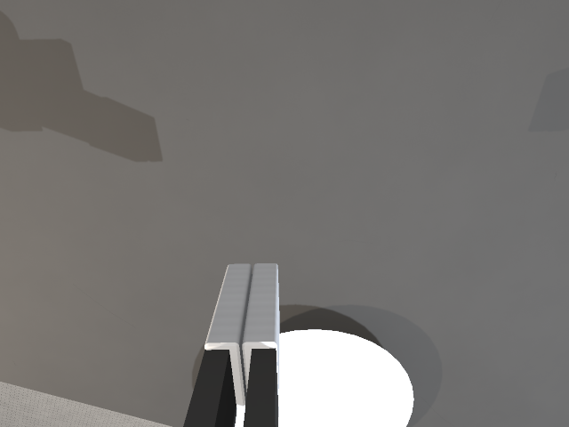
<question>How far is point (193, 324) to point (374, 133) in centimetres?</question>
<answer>19.4 cm.</answer>
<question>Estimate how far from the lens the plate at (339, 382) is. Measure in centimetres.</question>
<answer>25.5 cm.</answer>
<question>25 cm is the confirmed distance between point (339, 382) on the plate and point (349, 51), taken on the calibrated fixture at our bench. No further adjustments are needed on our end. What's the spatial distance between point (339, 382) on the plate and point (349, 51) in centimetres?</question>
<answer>25 cm.</answer>
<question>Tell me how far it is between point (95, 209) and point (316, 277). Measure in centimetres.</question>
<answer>15.8 cm.</answer>
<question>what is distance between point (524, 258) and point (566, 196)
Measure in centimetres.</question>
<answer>5 cm.</answer>
